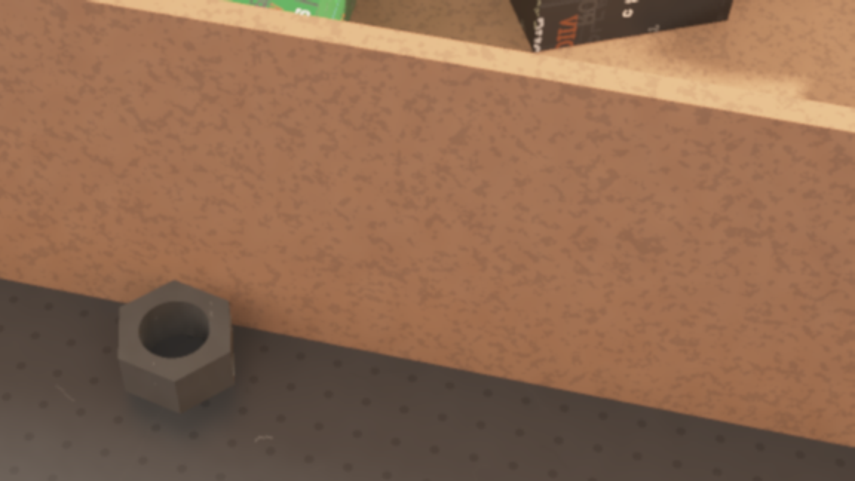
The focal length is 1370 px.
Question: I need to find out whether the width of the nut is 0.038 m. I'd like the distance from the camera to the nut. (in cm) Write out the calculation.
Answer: Actual size ≈ 3.2 cm
Edge pixels: (118, 349), (231, 344)
Size in pixels = √((231 − 118)² + (349 − 344)²) = 113 px
Distance = focal length × actual size / size in pixels = 1370 × 3.2 / 113 = 38.8 cm
